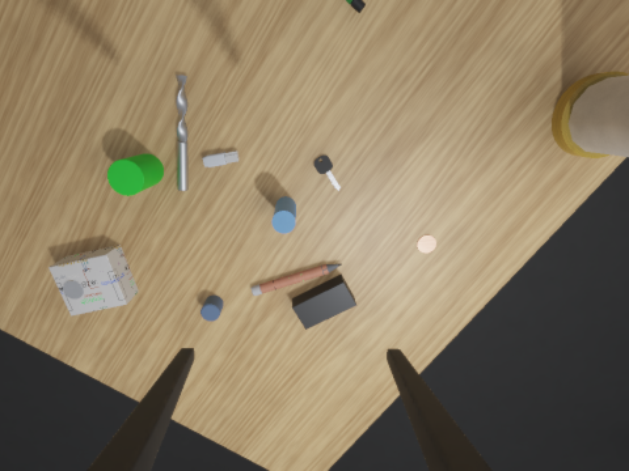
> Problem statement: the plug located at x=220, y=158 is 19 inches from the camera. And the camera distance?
19 inches
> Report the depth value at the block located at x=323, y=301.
approximately 21.1 inches
